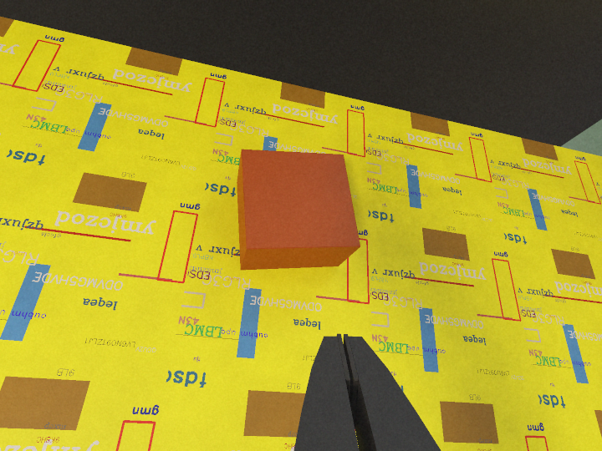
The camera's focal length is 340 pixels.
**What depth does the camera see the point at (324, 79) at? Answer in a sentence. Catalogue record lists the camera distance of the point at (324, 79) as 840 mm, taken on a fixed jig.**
Relative to the camera, the point at (324, 79) sits at a depth of 840 mm.

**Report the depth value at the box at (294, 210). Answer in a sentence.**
The distance between the lens and the box at (294, 210) is 340 mm.

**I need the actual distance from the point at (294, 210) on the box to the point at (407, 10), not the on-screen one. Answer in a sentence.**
As the crow flies, the point at (294, 210) on the box to the point at (407, 10) is 572 mm.

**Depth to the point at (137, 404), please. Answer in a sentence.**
The distance between the lens and the point at (137, 404) is 303 mm.

